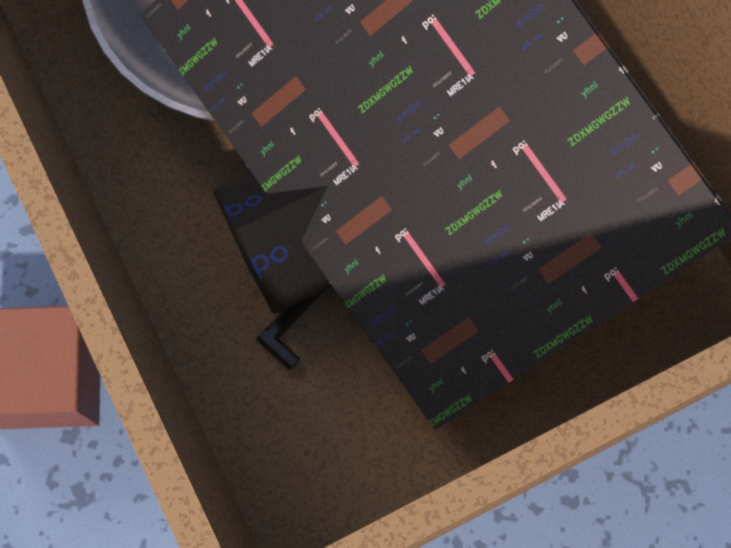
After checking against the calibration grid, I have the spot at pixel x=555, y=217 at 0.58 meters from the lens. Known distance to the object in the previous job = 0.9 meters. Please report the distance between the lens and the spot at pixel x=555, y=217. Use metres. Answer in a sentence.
It's 0.58 meters.
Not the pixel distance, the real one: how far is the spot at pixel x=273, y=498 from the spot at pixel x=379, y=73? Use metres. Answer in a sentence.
I get 0.236 meters.
